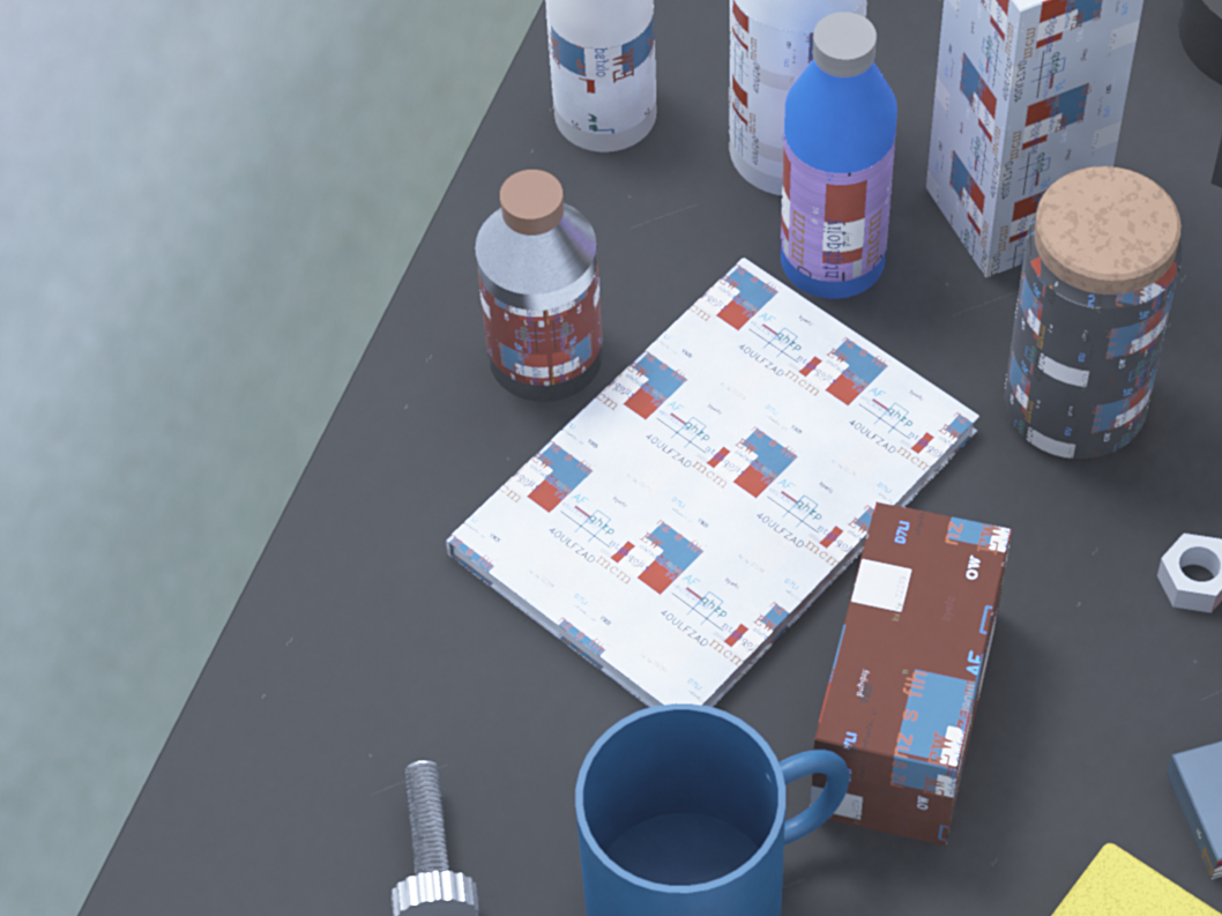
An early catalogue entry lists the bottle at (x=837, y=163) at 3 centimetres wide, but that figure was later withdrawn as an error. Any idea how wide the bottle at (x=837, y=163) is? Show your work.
Distance from the camera ≈ 141.2 cm
Opposite edges: (783, 153), (892, 156)
Size in the image = √((892 - 783)² + (156 - 153)²) = 109 px
Focal length ≈ 2850 px
Real size = distance from the camera × size in the image / focal length = 141.2 × 109 / 2850 = 5.4 cm
